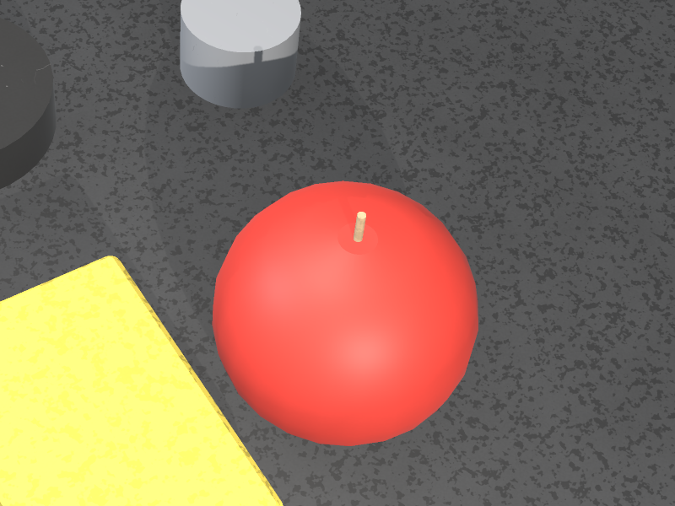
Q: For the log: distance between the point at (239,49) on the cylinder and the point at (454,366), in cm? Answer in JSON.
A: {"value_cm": 15.1}
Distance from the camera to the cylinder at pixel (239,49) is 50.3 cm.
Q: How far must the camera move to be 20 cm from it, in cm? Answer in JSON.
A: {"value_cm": 30.3}
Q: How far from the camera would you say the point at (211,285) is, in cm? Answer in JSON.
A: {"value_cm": 47.7}
